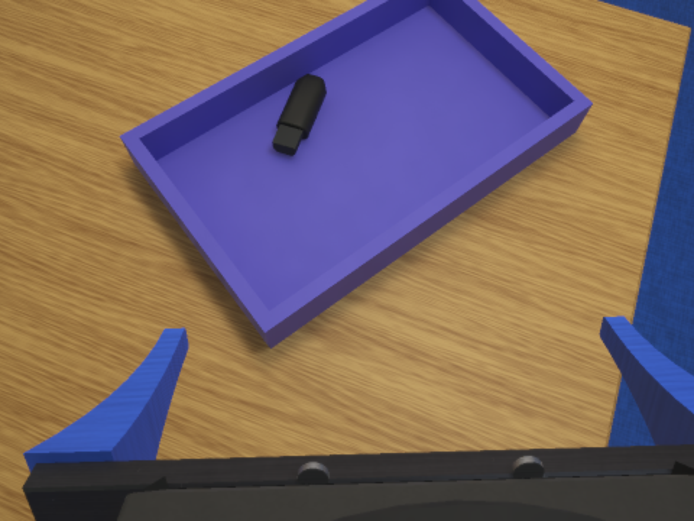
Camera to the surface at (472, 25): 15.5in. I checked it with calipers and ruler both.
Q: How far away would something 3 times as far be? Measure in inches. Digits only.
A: 46.5
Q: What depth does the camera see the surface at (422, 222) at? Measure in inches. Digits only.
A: 12.6
